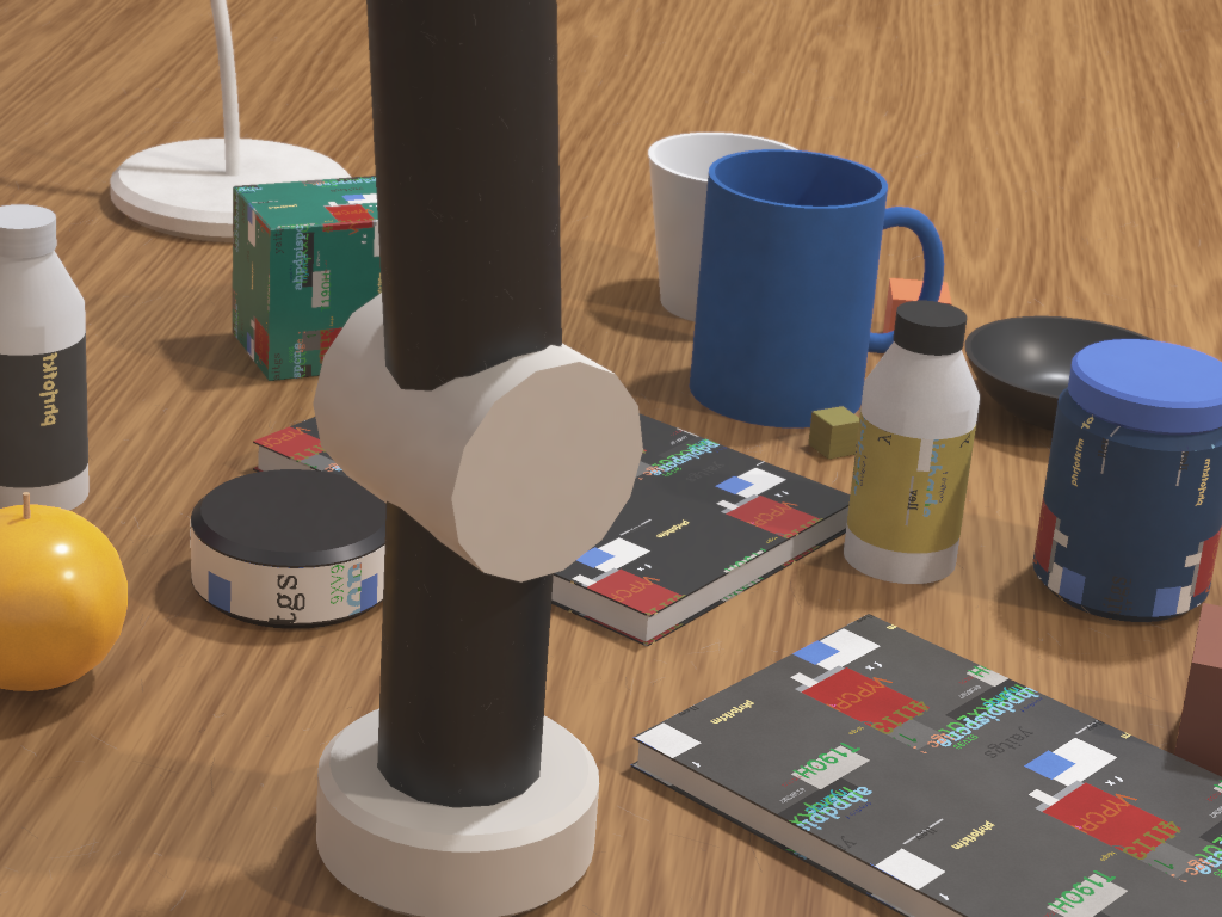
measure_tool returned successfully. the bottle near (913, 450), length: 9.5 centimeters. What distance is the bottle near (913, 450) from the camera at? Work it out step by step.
True span = 9.5 cm (given)
Edge pixels: (895, 582), (934, 301)
Span in the image = sqrt((934 - 895)^2 + (582 - 301)^2) = 284 px
Focal length ≈ 2500 px
Depth = focal length * true span / span in the image = 2500 * 9.5 / 284 = 83.6 cm
